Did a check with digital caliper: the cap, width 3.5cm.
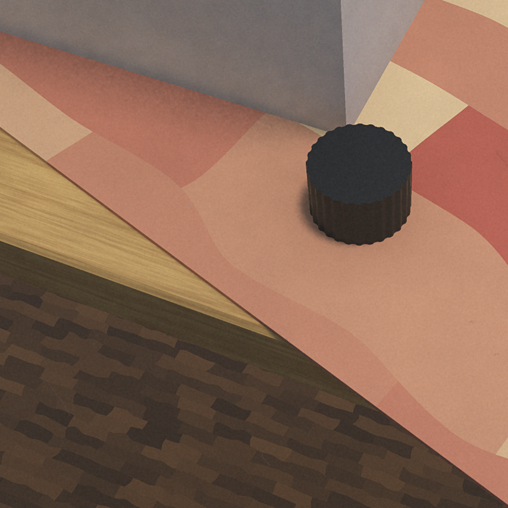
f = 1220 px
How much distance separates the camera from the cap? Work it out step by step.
True span = 3.5 cm (your figure)
Edges: (308, 188), (411, 180)
Apparent span = √((411 - 308)² + (188 - 180)²) = 103 px
Distance = focal length · true span / apparent span = 1220 · 3.5 / 103 = 41.5 cm
